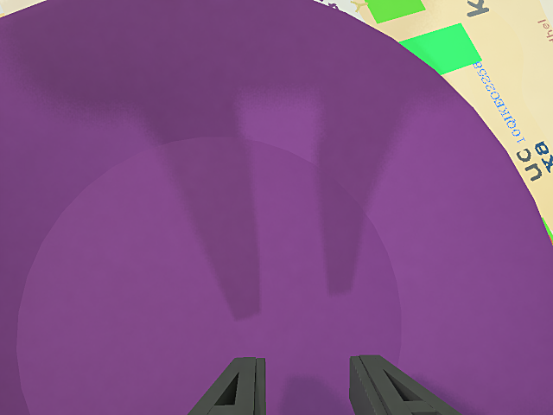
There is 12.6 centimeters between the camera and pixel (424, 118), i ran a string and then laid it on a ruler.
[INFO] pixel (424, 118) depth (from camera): 12.6 centimeters
